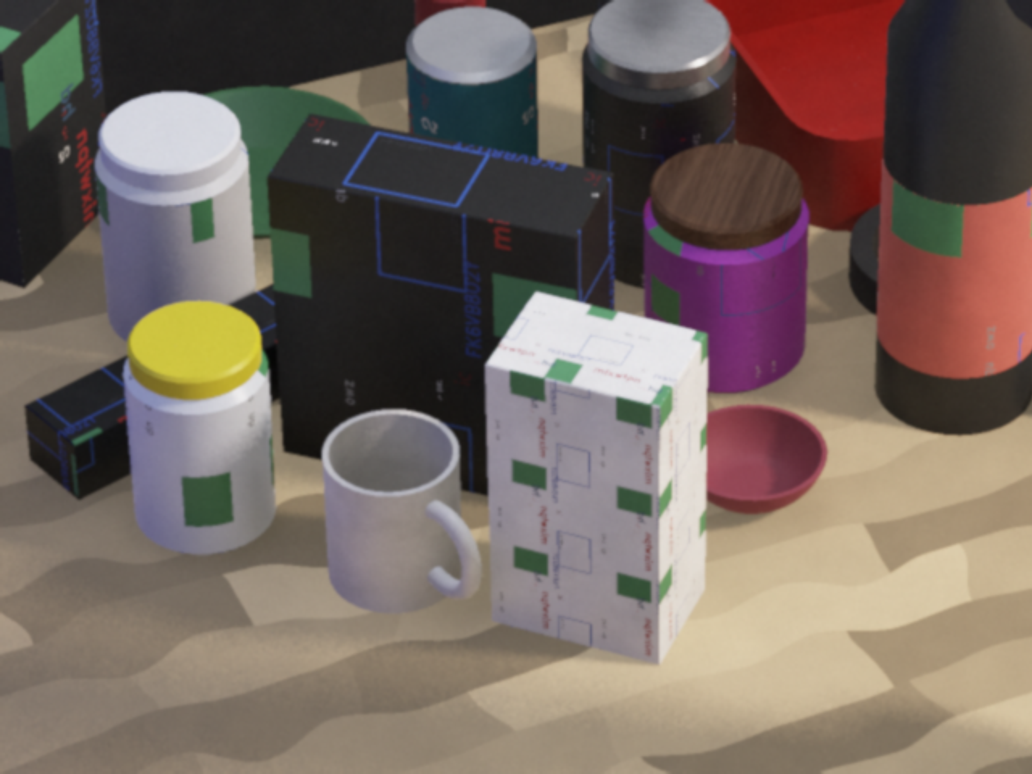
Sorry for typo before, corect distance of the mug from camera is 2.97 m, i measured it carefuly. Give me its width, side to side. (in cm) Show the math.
Distance from the camera ≈ 297.0 cm (given)
Edges: (326, 519), (460, 504)
Size in pixels = √((460 - 326)² + (519 - 504)²) = 135 px
Focal length ≈ 4920 px
Actual size = distance from the camera × size in pixels / focal length = 297.0 × 135 / 4920 = 8.1 cm
